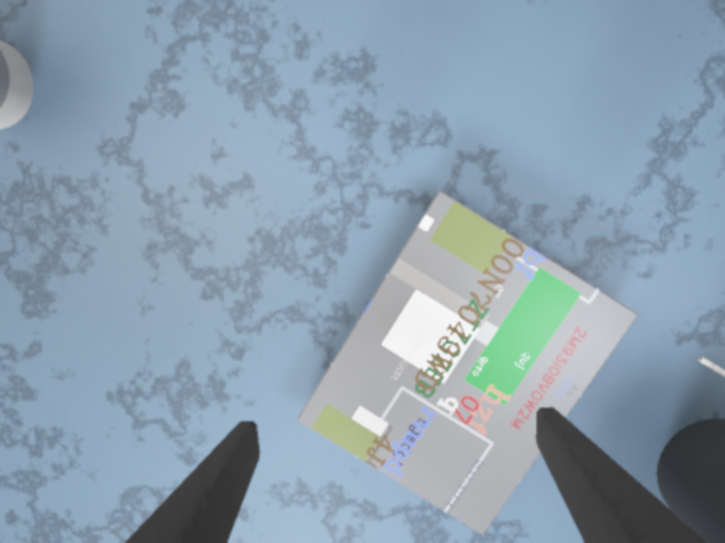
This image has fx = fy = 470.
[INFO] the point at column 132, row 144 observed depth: 10.3 inches
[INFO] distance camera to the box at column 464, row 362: 8.8 inches
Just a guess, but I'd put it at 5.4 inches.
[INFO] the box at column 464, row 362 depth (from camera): 8.8 inches
